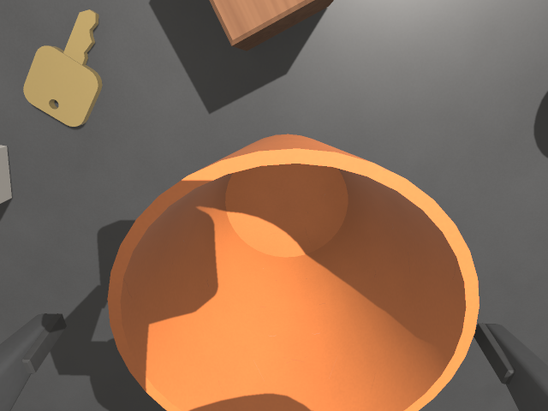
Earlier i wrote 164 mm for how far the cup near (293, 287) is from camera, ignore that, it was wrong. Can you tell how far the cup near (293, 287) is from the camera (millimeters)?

Roughly 154 mm.

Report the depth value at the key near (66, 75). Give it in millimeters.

I'd say 143 mm.

